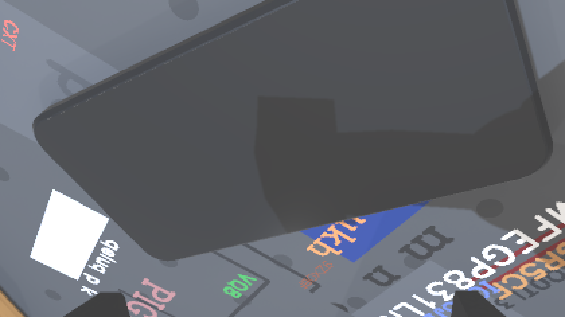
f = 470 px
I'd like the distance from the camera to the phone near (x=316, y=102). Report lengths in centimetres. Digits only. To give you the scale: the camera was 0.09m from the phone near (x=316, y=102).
9

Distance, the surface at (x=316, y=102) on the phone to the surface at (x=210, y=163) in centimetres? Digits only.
3.1

